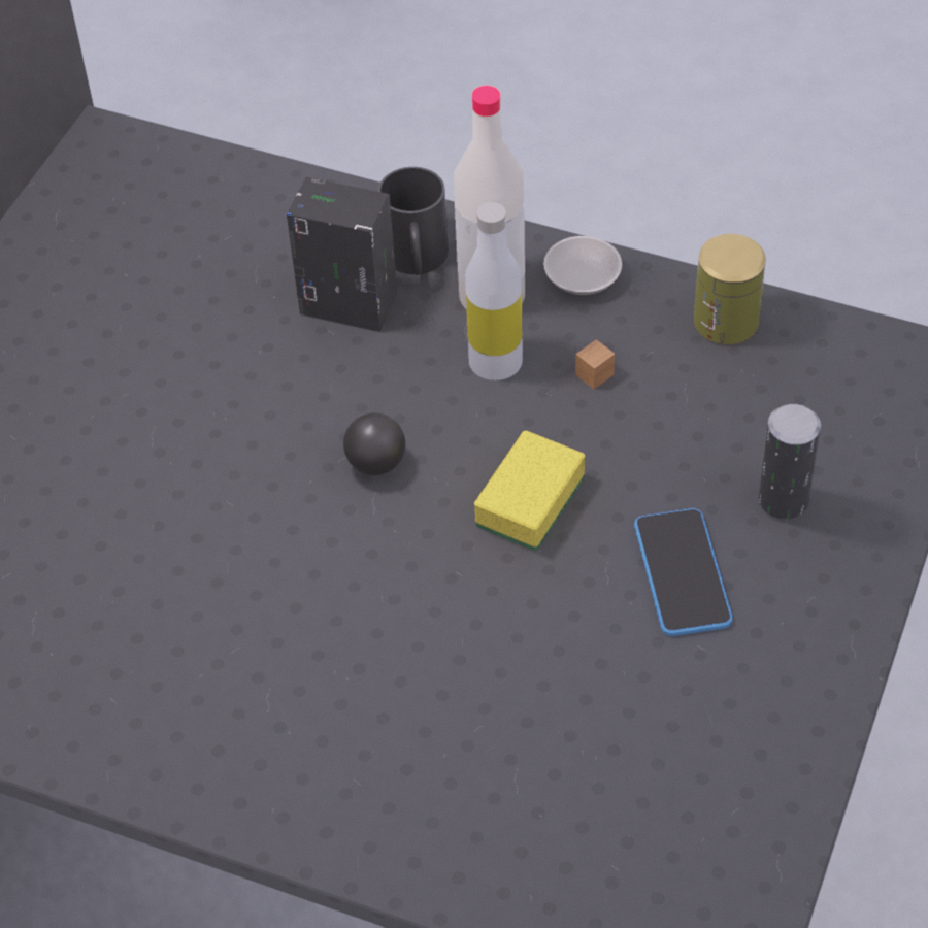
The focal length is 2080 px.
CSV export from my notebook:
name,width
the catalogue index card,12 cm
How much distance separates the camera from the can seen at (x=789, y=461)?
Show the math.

Physical span: about 5.1 cm
Edge pixels: (764, 458), (814, 465)
Span in pixels = sqrt((814 - 764)^2 + (465 - 458)^2) = 50 px
Depth = focal length * physical span / span in pixels = 2080 * 5.1 / 50 = 212.2 cm
